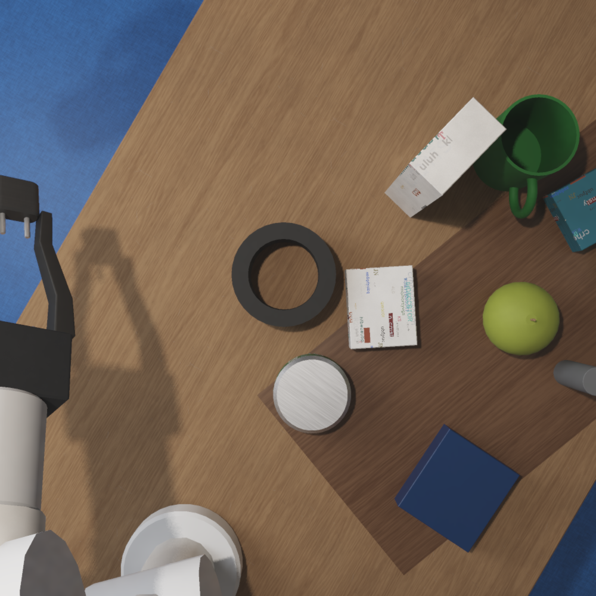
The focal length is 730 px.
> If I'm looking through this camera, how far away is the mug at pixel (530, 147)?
81.7 cm
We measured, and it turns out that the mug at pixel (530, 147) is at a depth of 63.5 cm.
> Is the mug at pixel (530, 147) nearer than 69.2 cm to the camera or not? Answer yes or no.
yes
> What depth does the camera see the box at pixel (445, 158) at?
49.5 cm
